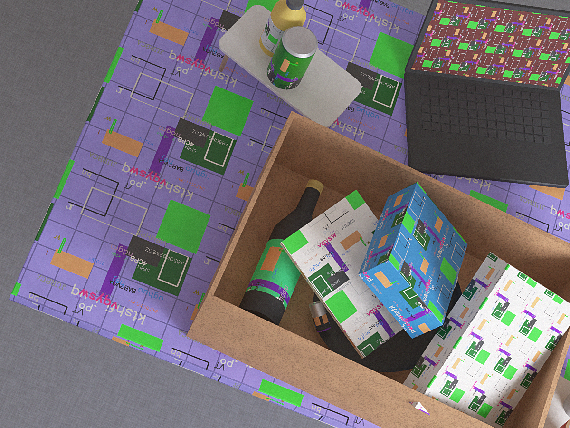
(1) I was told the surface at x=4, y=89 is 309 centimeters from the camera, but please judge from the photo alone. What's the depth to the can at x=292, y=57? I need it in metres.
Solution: approximately 2.95 meters
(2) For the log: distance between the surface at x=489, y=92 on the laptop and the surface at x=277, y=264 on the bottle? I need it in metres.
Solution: approximately 0.63 meters
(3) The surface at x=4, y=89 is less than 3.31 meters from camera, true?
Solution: no
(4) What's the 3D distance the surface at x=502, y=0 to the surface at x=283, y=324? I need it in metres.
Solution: approximately 1.85 meters
